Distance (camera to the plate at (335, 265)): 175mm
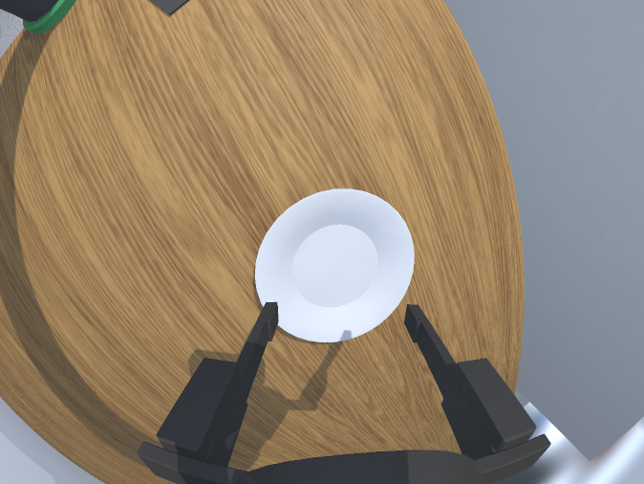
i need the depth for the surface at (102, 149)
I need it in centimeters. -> The camera is 12 centimetres from the surface at (102, 149).
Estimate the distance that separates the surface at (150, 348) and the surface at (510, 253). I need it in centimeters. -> 34.7 centimetres
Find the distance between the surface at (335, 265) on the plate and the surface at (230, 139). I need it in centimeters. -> 10.6 centimetres
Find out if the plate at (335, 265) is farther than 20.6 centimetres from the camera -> no
